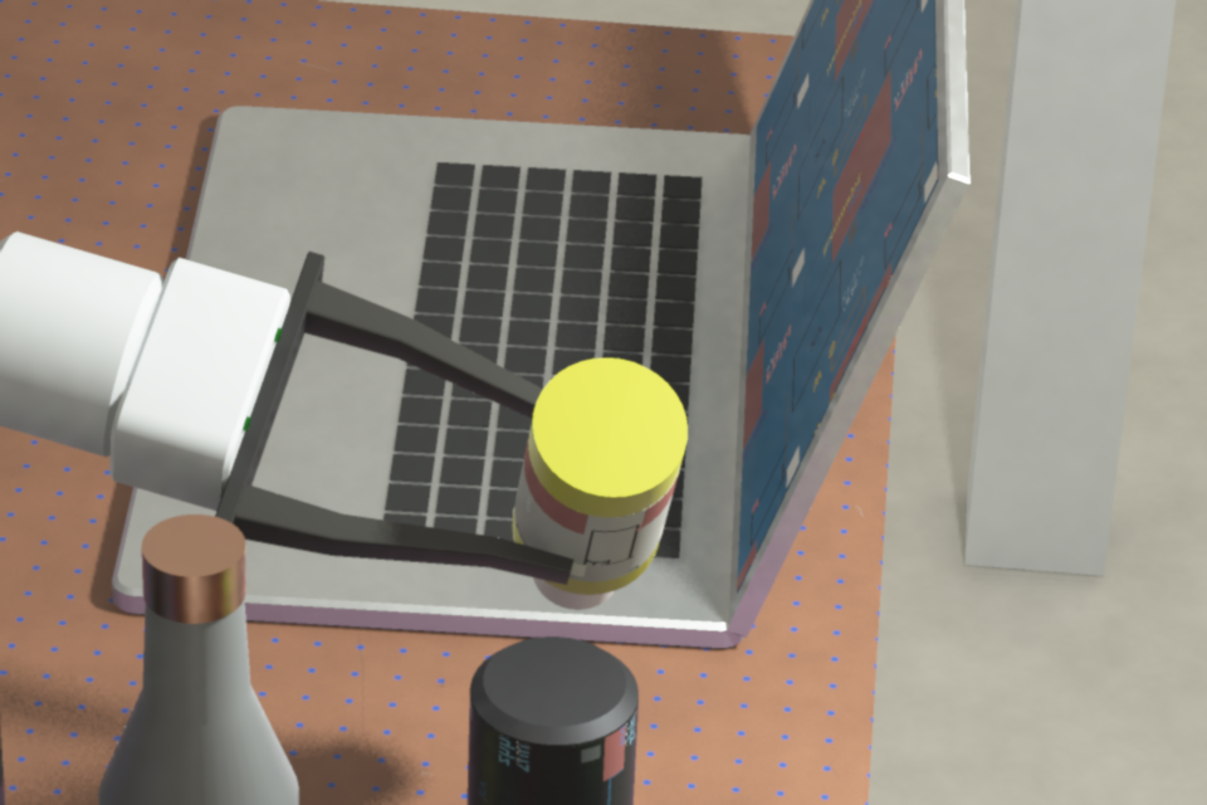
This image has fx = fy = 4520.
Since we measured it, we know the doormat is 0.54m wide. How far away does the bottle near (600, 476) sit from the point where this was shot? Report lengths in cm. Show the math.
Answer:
Physical size ~ 4.8 cm
Edges: (523, 466), (669, 503)
Size in pixels = sqrt((669 - 523)**2 + (503 - 466)**2) = 151 px
Depth = focal length * physical size / size in pixels = 4520 * 4.8 / 151 = 143.7 cm
